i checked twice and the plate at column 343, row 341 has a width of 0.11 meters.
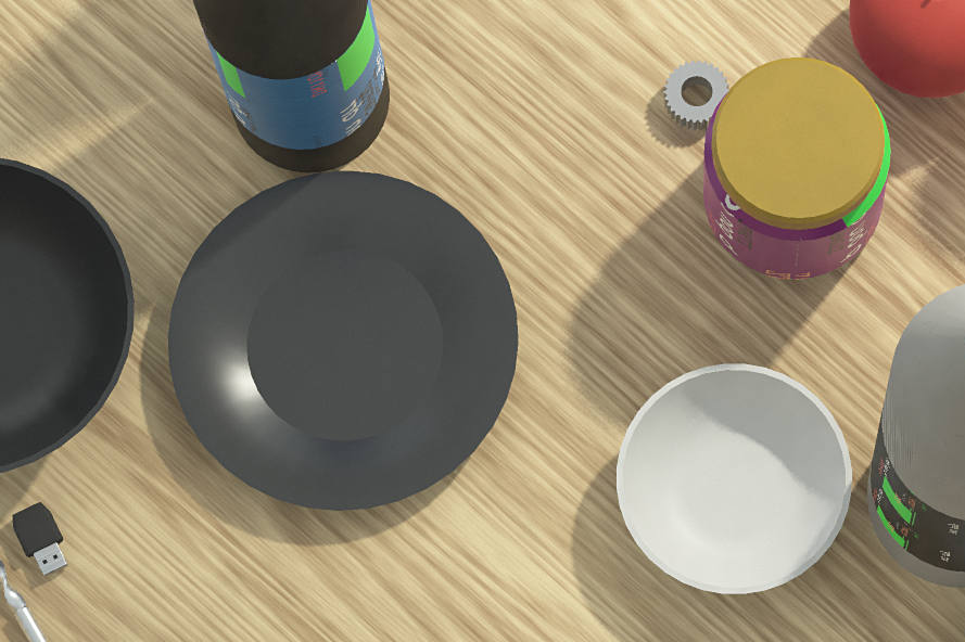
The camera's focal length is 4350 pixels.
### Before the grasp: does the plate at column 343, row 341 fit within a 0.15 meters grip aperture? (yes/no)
yes

